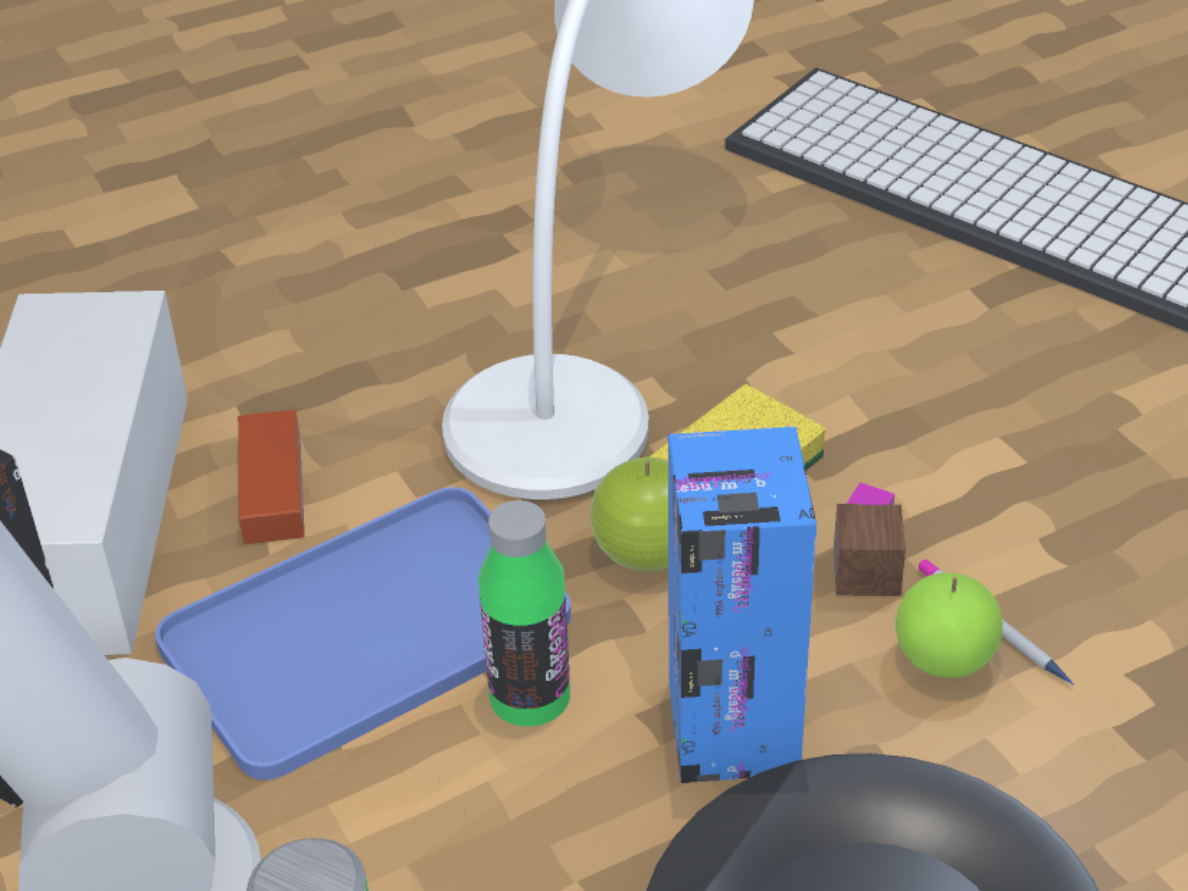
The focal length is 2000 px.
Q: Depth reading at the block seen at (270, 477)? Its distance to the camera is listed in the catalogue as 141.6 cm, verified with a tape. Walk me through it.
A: Depth ≈ 141.6 cm, as given
Answer: 141.6 cm
